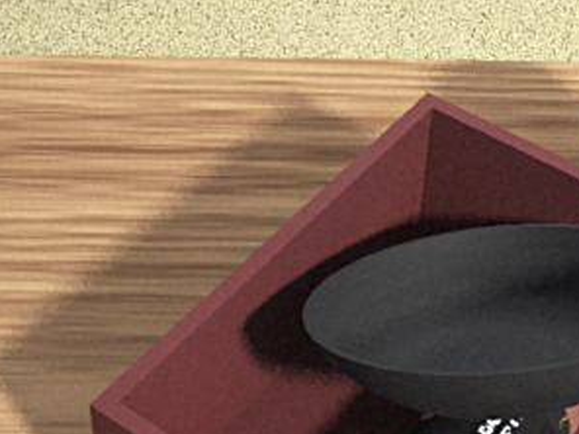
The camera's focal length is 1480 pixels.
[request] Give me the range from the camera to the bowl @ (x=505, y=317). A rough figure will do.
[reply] It's 55 cm away.
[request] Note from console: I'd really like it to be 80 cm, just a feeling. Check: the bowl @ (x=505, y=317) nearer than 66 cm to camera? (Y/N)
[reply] Y
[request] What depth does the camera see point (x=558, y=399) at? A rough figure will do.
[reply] It's about 45 cm away.
